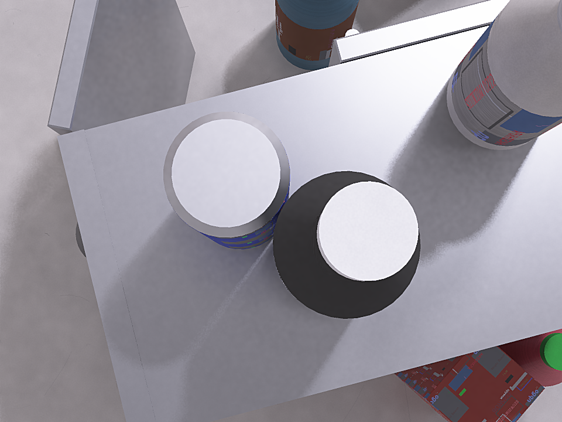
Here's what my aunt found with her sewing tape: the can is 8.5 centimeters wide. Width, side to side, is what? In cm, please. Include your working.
Actual span ~ 8.5 cm (from the question)
There's nothing to calculate: the width is 8.5 cm.
